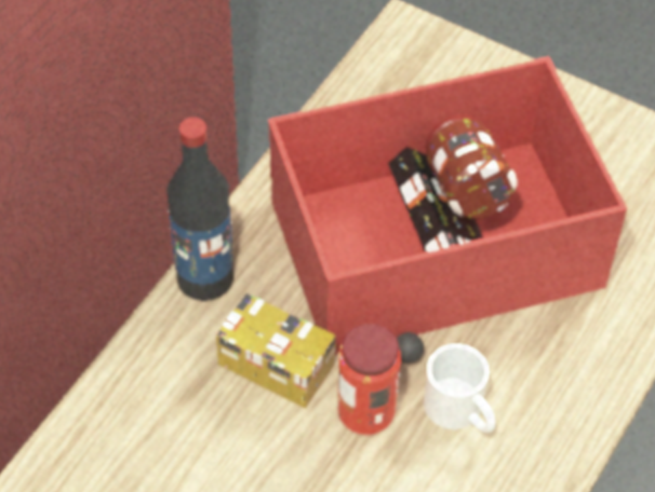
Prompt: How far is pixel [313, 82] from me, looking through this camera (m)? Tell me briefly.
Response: Estimated at 3.34 m.

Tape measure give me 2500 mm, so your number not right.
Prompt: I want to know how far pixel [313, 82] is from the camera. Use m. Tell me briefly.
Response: The stated value is 2.5 m.

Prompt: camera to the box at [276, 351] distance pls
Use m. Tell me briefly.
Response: The camera is 1.44 m from the box at [276, 351].

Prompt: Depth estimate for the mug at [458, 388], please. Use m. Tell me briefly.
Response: That's 1.48 m.

